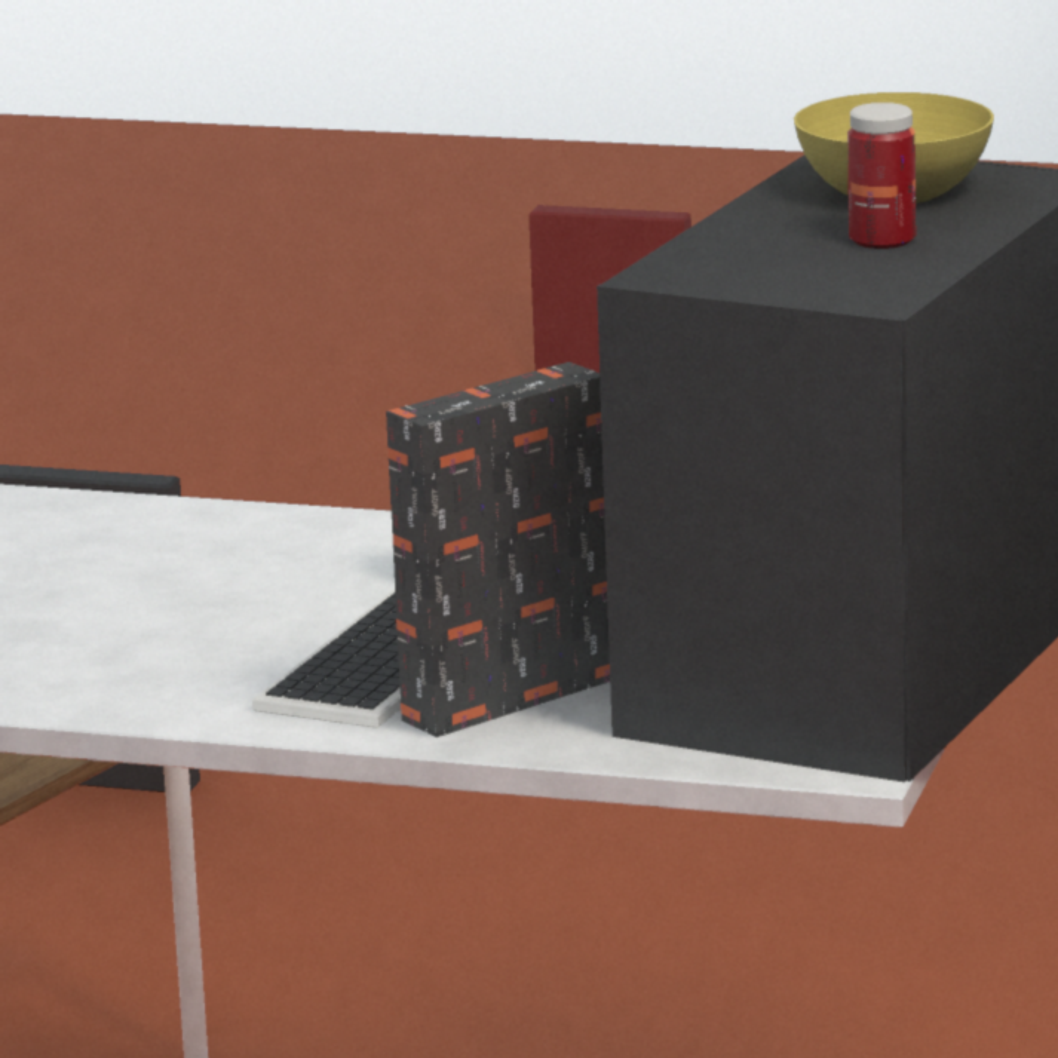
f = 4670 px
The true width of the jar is 0.06 meters.
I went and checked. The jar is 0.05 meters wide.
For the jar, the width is 0.05 meters.
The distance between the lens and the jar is 3.57 meters.
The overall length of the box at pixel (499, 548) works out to 0.27 meters.
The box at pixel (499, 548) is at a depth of 3.65 meters.
